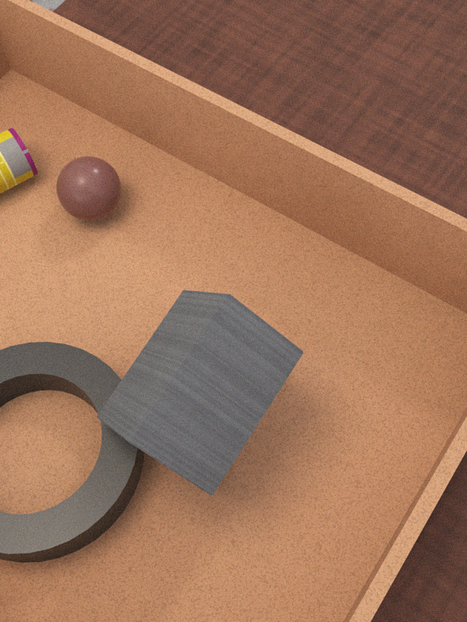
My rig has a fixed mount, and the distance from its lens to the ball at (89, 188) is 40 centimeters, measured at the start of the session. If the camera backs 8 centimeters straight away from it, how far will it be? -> That would be 48 centimeters.
